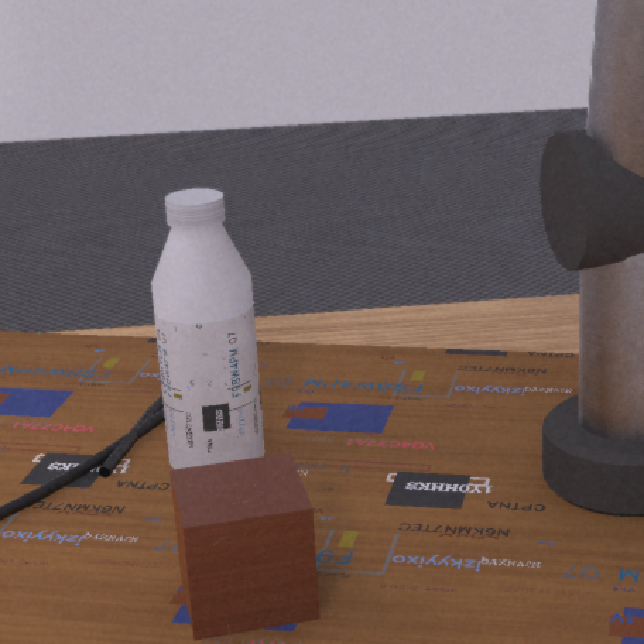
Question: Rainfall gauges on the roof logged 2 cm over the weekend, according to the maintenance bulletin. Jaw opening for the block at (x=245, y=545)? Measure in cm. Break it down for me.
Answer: Distance ≈ 64.2 cm
Edge pixels: (178, 555), (313, 536)
Span in the image = √((313 - 178)² + (555 - 536)²) = 136 px
Focal length ≈ 1460 px
True span = distance · span in the image / focal length = 64.2 · 136 / 1460 = 6.0 cm
